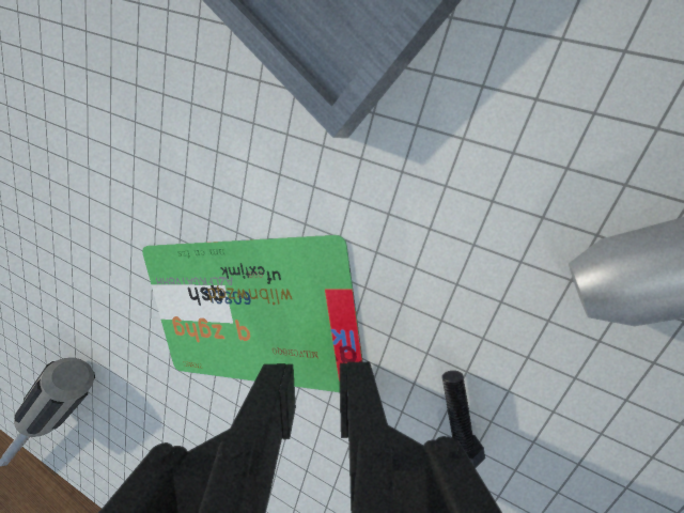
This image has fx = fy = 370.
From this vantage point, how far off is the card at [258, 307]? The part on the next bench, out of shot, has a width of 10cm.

12.7cm

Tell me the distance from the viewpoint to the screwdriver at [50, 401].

16.3cm

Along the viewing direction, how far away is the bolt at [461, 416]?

10.1cm

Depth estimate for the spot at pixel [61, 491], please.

23.6cm

